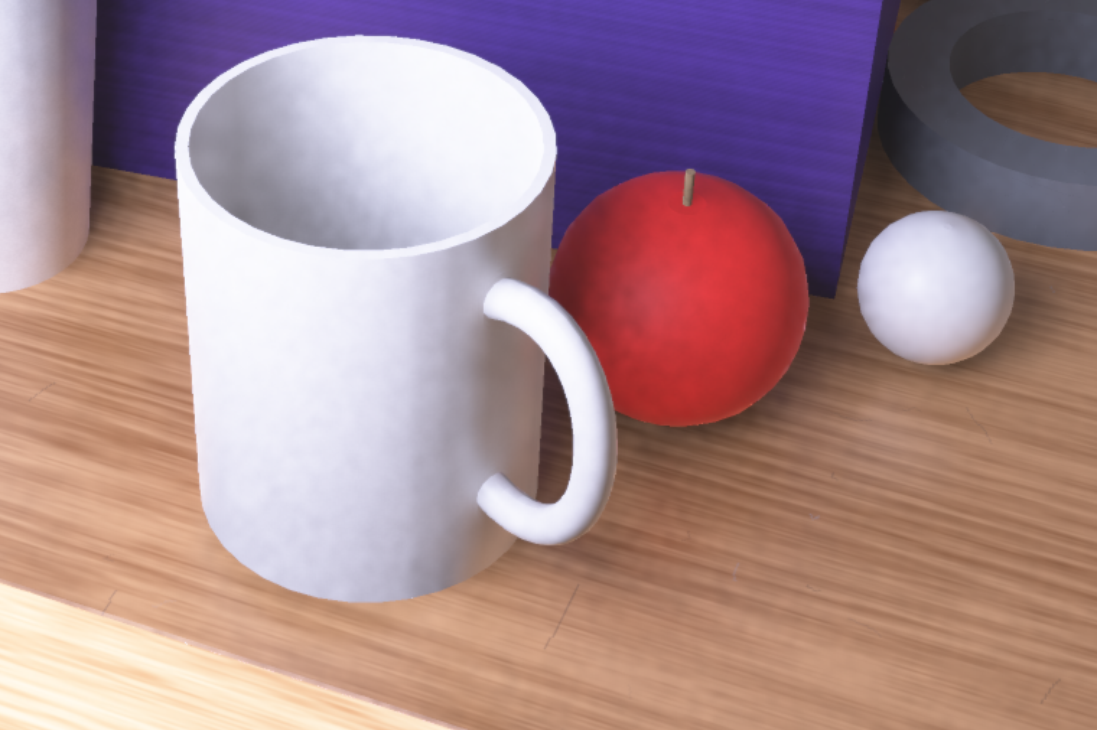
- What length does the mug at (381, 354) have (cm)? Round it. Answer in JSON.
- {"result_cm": 14}
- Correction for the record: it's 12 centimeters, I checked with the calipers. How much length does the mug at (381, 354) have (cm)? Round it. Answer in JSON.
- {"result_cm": 12}
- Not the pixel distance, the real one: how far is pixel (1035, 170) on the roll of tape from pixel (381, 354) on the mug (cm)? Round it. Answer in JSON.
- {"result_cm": 22}
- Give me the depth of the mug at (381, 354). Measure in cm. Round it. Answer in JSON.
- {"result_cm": 45}
